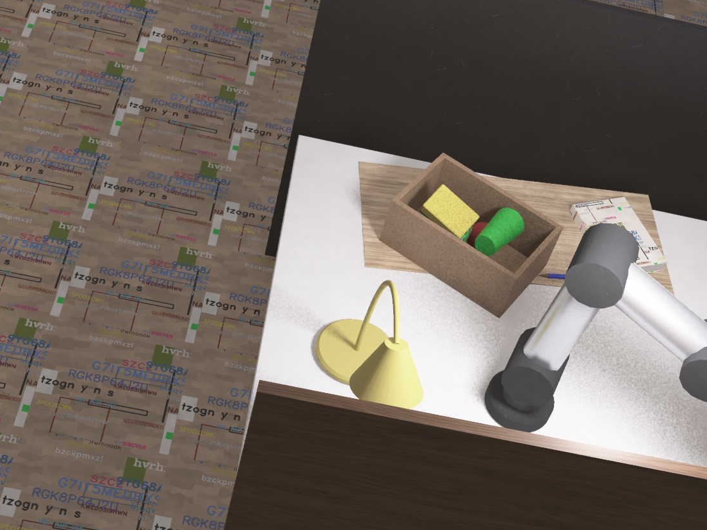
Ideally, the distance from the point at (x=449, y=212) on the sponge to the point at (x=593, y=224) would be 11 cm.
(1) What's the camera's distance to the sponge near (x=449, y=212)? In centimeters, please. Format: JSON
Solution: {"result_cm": 268}
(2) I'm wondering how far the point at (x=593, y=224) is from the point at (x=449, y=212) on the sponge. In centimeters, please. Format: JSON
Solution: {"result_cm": 39}
